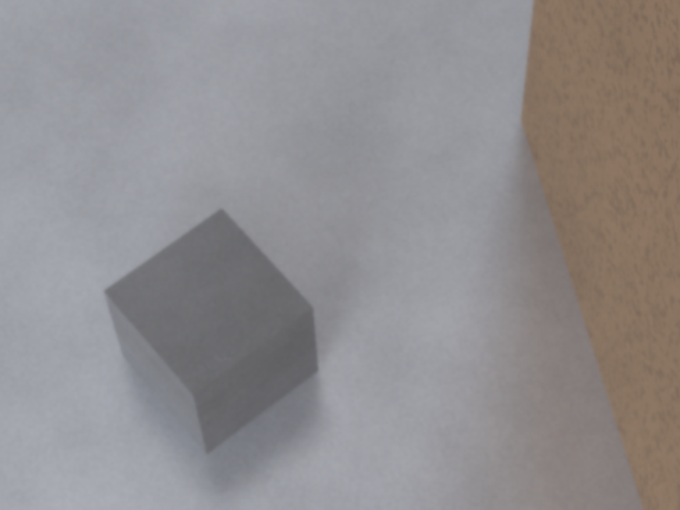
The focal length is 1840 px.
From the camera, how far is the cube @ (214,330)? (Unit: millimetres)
299
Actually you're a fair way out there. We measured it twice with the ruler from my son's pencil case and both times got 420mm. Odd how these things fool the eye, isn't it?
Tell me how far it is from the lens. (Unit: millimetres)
420
